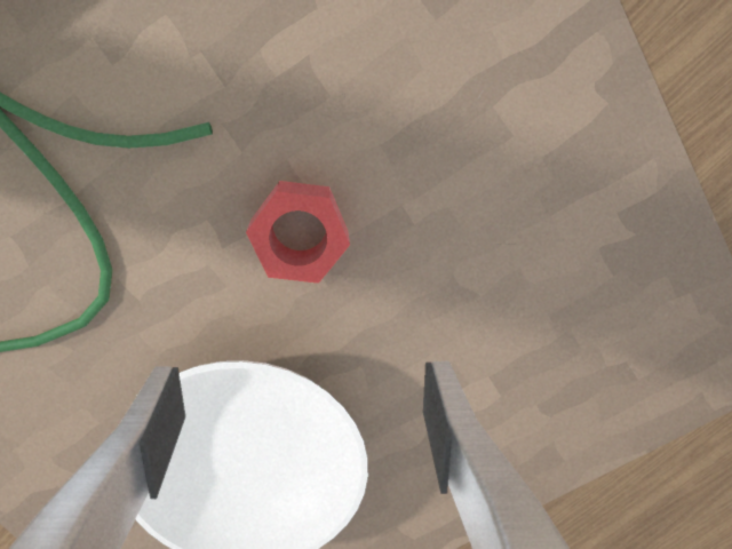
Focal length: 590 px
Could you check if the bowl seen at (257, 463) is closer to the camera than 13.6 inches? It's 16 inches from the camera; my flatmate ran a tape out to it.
Nope
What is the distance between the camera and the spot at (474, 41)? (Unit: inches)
12.6
